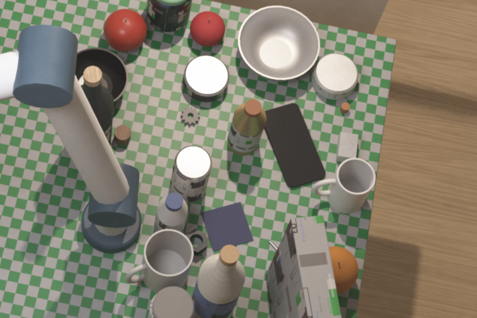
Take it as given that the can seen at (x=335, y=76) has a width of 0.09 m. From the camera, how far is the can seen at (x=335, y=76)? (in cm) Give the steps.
Real size = 9.0 cm (given)
Endpoints: (314, 68), (356, 84)
Apparent size = √((356 − 314)² + (84 − 68)²) = 45 px
Focal length ≈ 1390 px
Depth = focal length × real size / apparent size = 1390 × 9.0 / 45 = 278.0 cm
